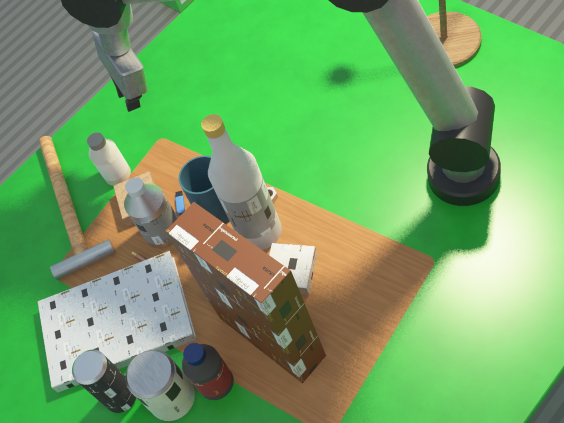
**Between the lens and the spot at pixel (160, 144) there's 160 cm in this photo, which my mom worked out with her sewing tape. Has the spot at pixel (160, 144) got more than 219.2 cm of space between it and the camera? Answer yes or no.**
no

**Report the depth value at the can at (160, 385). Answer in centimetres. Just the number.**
121.6

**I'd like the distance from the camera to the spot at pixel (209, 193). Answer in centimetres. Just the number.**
139.1

